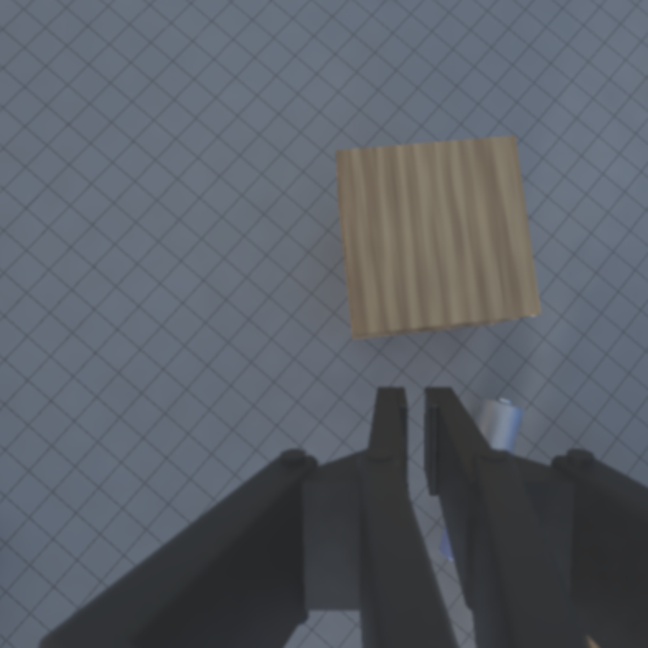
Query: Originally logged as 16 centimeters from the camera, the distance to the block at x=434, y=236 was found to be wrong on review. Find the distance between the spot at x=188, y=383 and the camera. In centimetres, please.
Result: 17.3
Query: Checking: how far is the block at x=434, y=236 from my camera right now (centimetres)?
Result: 12.5
